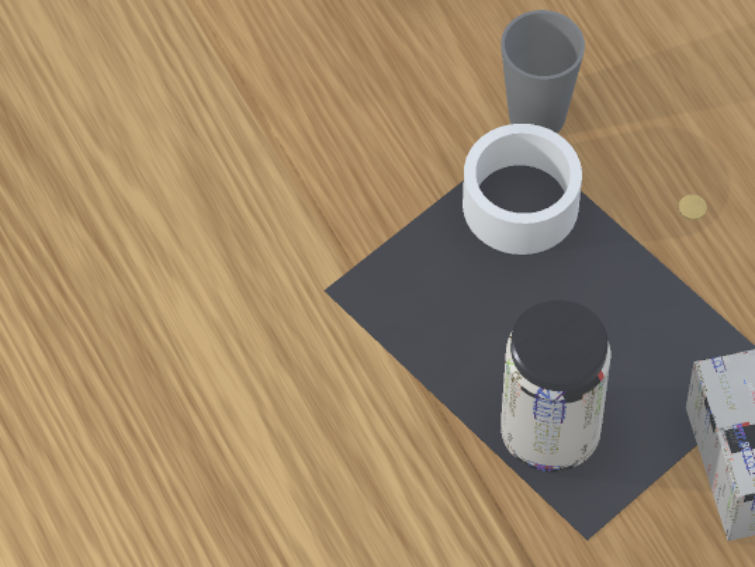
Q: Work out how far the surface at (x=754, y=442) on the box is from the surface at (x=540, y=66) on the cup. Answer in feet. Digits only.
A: 1.3
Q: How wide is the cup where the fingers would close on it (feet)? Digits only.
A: 0.2
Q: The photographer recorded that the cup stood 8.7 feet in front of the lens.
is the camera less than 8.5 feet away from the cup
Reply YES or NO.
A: NO
